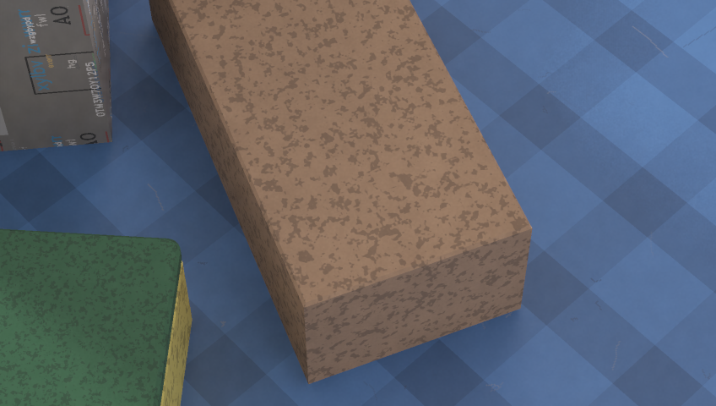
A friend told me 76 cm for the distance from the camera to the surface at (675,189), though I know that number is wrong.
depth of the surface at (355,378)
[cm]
Approx. 45.8 cm

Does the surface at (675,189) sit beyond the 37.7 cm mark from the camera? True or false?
True

